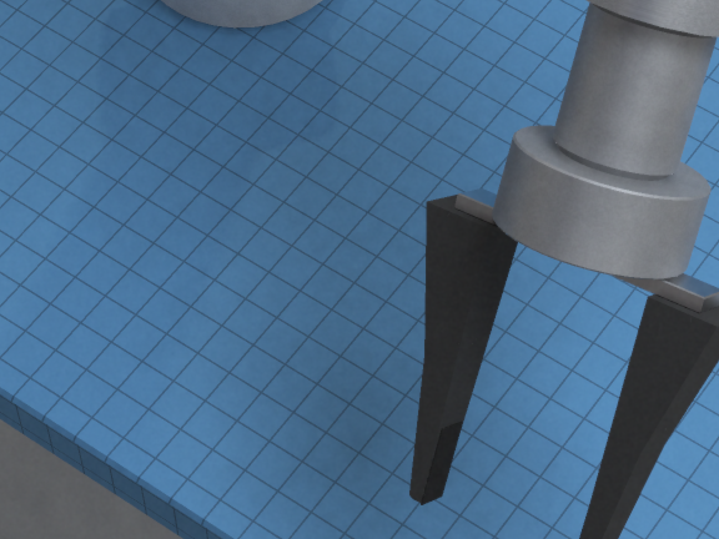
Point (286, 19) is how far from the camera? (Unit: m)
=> The camera is 1.104 metres from point (286, 19).
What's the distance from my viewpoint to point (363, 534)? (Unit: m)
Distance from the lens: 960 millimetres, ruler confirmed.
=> It's 0.96 metres away.
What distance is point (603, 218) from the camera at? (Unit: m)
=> The camera is 0.766 metres from point (603, 218).
